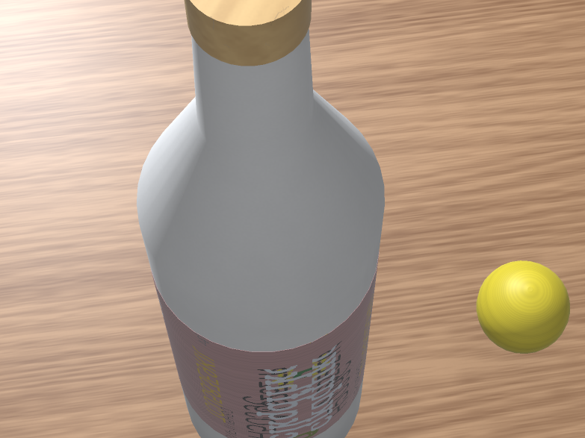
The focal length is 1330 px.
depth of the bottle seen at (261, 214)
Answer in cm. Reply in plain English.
36.6 cm, roughly.

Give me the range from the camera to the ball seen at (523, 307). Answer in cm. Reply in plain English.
Maybe 54.9 cm.

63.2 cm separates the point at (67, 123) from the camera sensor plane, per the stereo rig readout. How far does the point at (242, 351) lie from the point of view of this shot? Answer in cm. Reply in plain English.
Depth: 42.4 cm.

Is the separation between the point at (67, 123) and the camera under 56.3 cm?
No.

